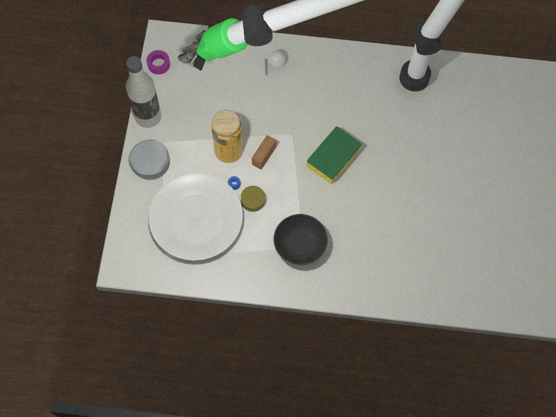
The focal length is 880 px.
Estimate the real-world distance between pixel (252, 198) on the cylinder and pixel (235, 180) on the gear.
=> ~0.06 m
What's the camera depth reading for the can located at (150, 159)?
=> ~1.91 m
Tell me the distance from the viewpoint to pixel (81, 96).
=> ~3.05 m
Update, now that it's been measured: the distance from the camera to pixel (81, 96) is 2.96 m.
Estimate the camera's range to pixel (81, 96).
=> 2.96 m
